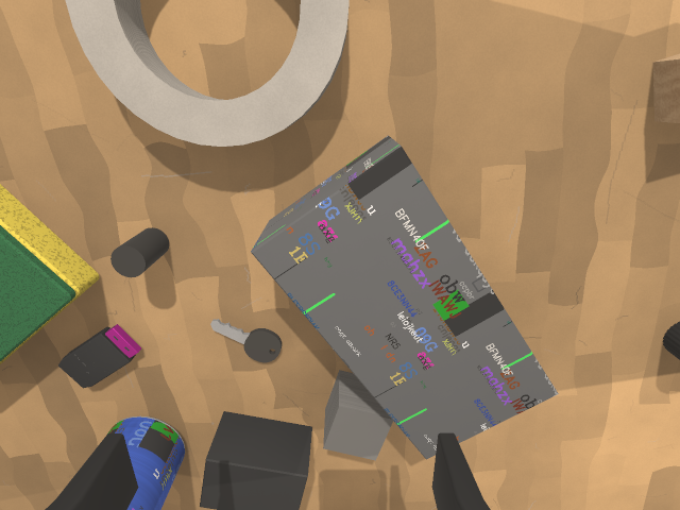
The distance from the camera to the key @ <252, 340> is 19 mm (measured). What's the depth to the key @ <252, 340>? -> About 246 mm, going by the photo. Is 19 mm a typo?
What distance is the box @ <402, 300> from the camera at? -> 182 mm from the camera.
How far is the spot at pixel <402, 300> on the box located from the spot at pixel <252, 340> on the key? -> Looks like 109 mm.
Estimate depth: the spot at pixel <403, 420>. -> Its depth is about 208 mm.
